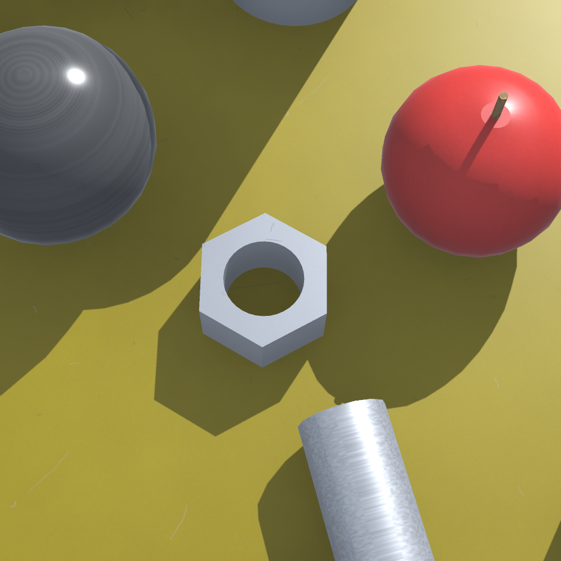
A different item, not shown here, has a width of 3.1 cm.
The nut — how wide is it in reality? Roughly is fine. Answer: 4 cm
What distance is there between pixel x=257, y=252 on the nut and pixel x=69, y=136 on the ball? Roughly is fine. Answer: 7 cm
